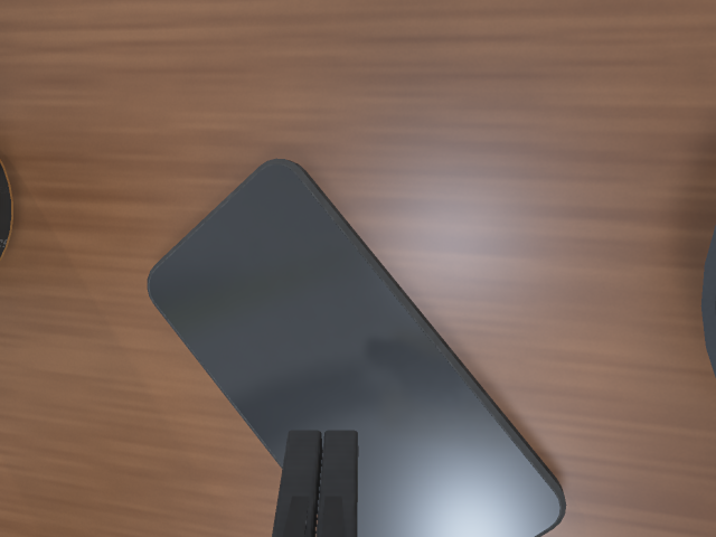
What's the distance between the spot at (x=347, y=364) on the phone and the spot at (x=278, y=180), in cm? 6.1 centimeters
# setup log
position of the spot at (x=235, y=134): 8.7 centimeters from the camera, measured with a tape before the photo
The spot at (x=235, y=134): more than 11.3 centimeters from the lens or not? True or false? False
